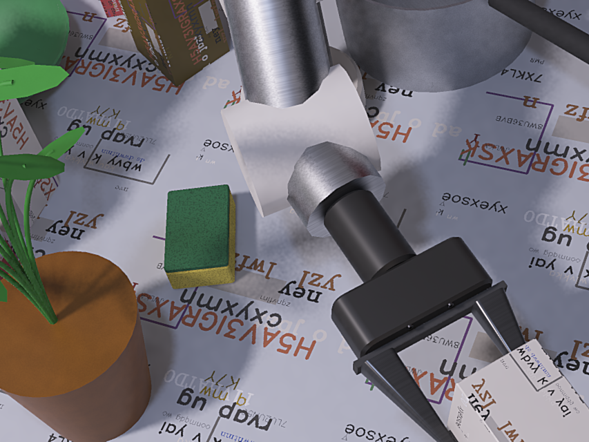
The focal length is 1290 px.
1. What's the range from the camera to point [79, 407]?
~1009mm.
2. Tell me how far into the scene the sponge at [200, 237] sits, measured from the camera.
~1156mm.
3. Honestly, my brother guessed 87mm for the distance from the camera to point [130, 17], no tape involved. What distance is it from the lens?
~1299mm.
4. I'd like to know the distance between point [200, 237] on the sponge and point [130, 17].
~274mm.
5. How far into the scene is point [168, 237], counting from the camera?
~1162mm.
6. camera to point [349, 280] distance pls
~1143mm.
